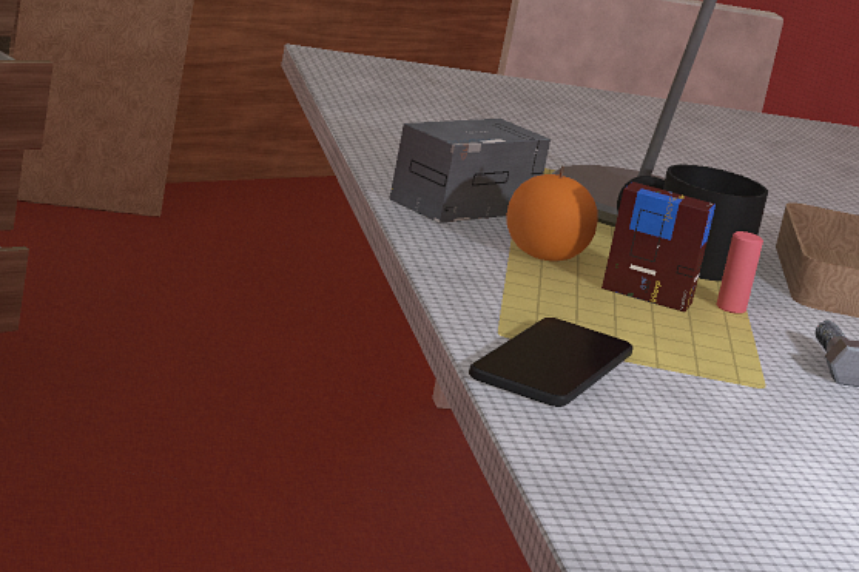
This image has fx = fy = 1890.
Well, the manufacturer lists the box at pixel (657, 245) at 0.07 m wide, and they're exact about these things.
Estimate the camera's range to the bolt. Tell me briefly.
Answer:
Depth: 1.35 m.
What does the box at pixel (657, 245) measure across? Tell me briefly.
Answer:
0.07 m
